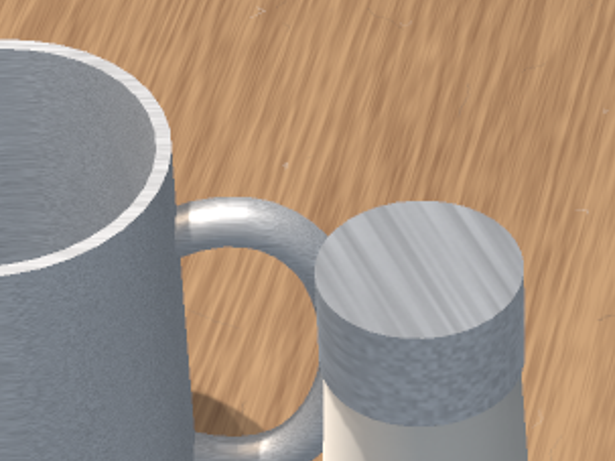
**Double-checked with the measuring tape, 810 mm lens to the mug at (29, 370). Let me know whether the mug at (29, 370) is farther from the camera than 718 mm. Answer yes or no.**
Yes

